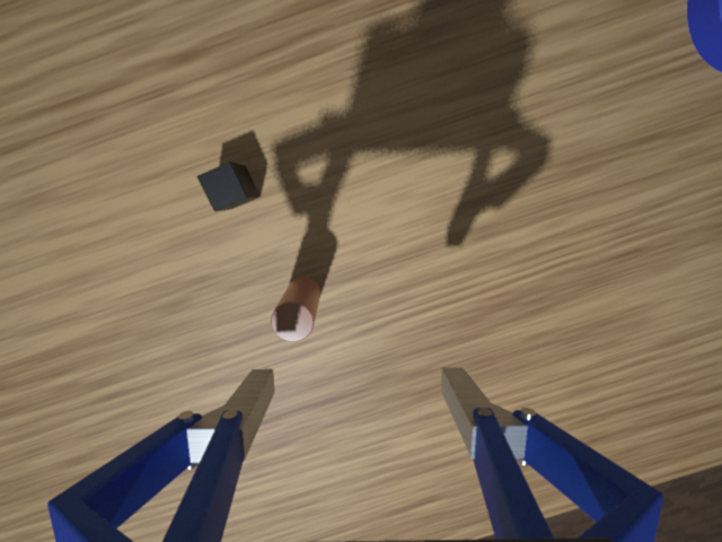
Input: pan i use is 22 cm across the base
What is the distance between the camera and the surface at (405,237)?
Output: Along the camera's viewing axis, the surface at (405,237) is 22 cm out.
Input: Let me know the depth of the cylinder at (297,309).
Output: The cylinder at (297,309) sits 17 cm from the camera.
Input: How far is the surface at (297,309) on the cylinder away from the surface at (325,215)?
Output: The 3D distance between the surface at (297,309) on the cylinder and the surface at (325,215) comes to 7 cm.
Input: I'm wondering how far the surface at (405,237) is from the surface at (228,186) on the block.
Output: From the surface at (228,186) on the block to the surface at (405,237) it is 11 cm.
